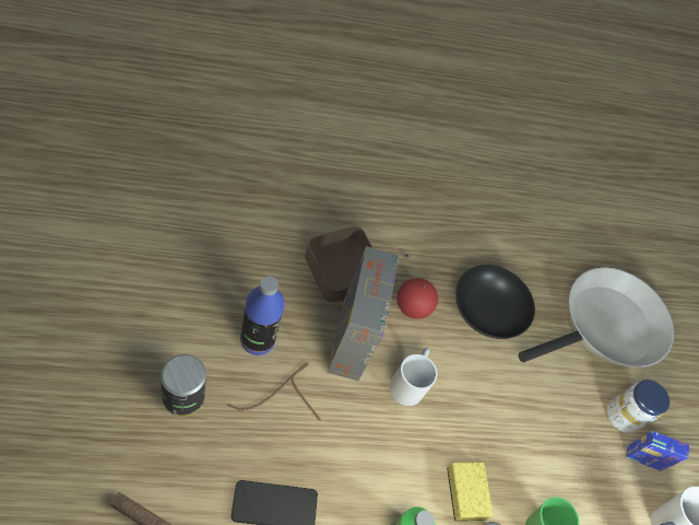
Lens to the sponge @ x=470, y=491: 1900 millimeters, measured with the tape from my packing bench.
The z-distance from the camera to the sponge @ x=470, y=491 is 1900 millimeters.
